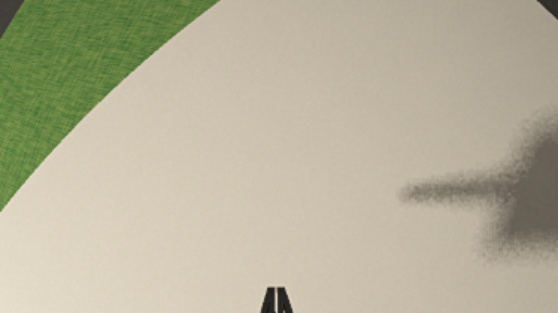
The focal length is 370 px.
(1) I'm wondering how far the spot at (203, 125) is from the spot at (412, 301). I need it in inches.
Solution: 6.6 in
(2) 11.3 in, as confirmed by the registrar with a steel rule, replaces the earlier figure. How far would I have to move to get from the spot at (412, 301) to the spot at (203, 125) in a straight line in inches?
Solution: 11.3 in
